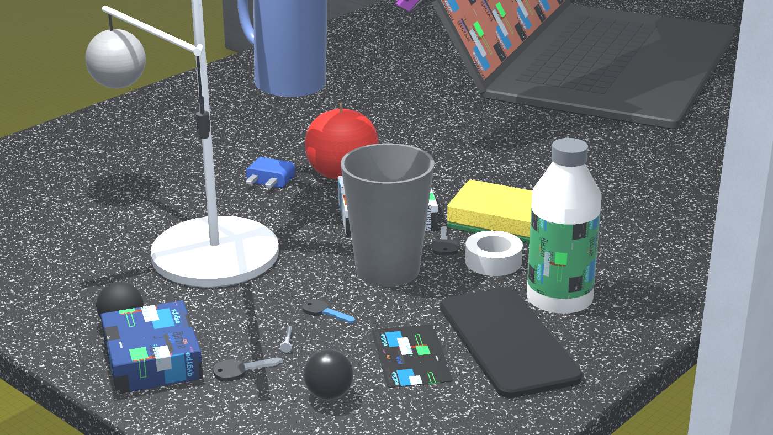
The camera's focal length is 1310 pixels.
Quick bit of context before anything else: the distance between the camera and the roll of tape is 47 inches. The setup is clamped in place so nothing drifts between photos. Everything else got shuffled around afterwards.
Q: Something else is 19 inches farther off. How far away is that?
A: 66 inches
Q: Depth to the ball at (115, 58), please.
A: 47.9 inches
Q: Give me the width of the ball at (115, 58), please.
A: 2.2 inches
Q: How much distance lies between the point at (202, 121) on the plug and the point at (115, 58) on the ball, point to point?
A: 9.9 inches
